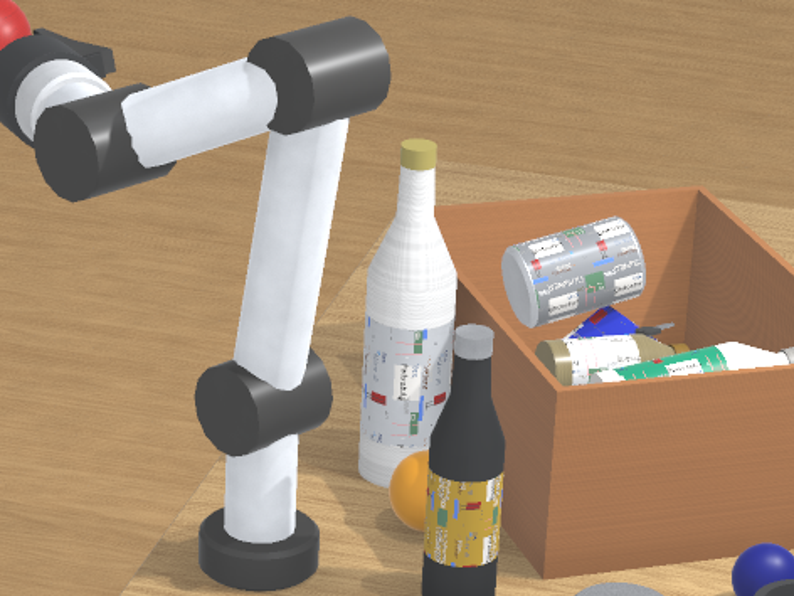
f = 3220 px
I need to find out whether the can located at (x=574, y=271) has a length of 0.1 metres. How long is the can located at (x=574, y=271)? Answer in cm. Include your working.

Distance ≈ 281.9 cm
Endpoints: (507, 291), (641, 252)
Span in pixels = sqrt((641 - 507)^2 + (291 - 252)^2) = 140 px
Actual span = distance * span in pixels / focal length = 281.9 * 140 / 3220 = 12.3 cm
